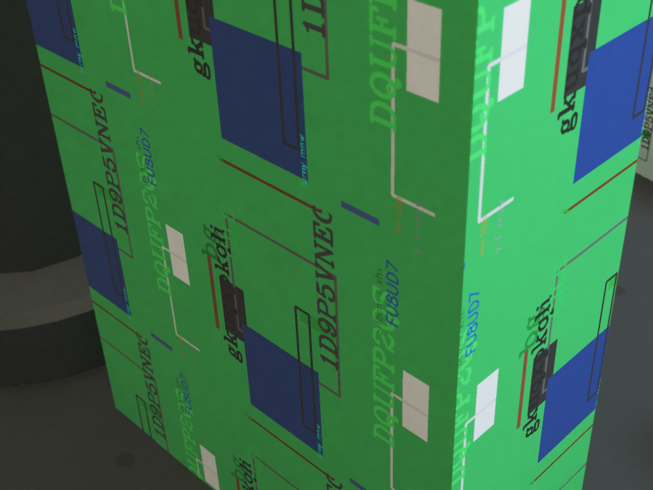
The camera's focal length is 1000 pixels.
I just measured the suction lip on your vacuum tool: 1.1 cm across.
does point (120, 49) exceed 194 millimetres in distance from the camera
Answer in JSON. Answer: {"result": true}
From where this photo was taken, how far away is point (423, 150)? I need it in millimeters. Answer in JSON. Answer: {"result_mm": 191}
